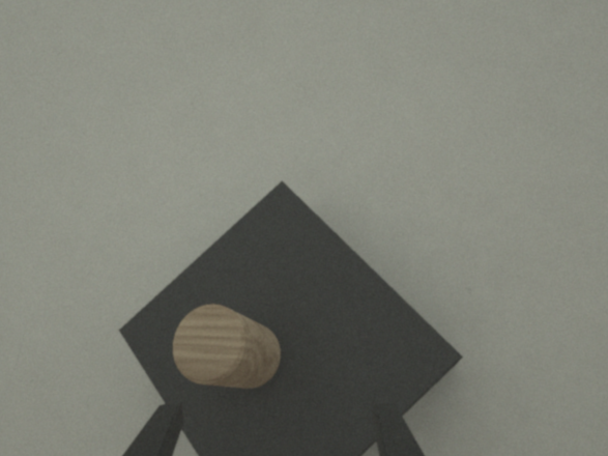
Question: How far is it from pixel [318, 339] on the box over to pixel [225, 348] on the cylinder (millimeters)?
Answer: 51 mm

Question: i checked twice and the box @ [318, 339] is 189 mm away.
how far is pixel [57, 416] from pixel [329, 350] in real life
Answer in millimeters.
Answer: 166 mm

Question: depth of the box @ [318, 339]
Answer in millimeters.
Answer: 189 mm

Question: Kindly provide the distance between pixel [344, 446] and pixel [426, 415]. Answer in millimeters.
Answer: 51 mm

